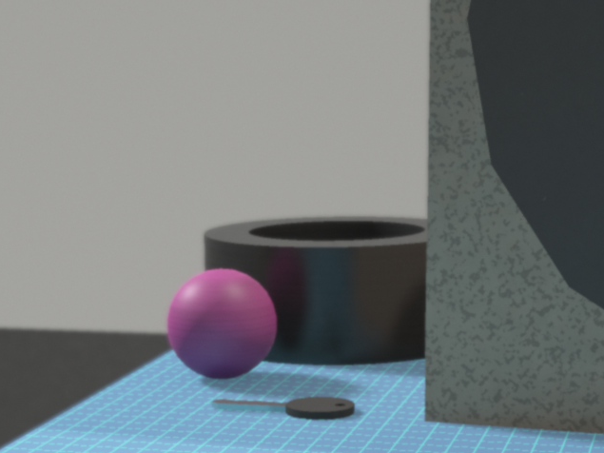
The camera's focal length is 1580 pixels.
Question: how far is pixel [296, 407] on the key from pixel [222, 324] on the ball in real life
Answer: approximately 5.7 cm

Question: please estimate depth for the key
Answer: approximately 55.4 cm

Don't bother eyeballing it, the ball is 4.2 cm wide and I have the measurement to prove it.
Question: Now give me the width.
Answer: 4.2 cm

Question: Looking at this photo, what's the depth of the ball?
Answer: approximately 60.3 cm

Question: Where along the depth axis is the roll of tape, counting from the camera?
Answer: approximately 64 cm

